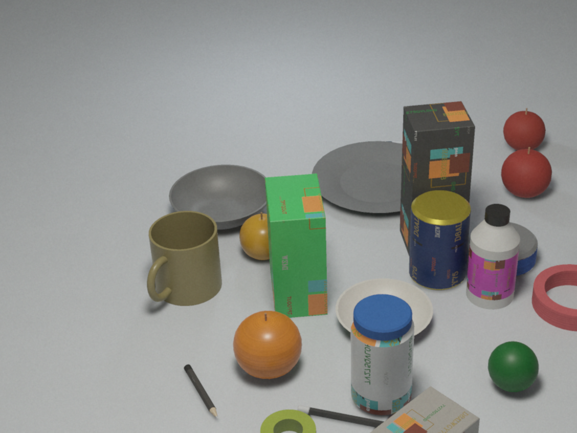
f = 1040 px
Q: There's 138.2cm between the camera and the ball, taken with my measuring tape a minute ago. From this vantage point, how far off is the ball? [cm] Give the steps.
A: Distance = 138.2 cm (from the question)
There's nothing to calculate: the depth is 138.2 cm.
